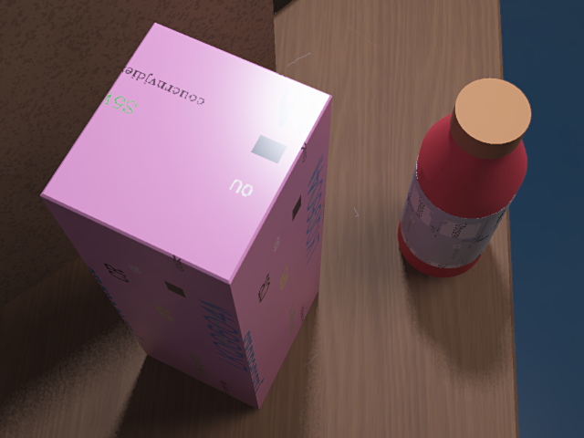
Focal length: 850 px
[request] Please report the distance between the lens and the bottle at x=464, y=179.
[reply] ~35.7 cm
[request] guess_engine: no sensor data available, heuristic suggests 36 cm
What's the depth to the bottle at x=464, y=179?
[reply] ~35.7 cm
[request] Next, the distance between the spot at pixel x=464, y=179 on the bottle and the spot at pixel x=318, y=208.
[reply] ~6.6 cm
